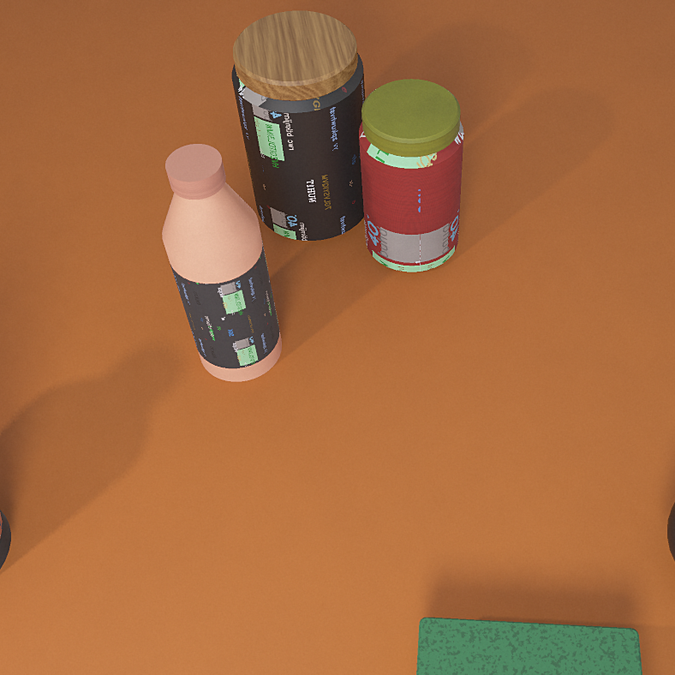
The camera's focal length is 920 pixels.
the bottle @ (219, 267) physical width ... 2 inches
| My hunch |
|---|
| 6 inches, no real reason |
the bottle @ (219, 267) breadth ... 2 inches
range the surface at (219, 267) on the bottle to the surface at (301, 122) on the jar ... 5 inches
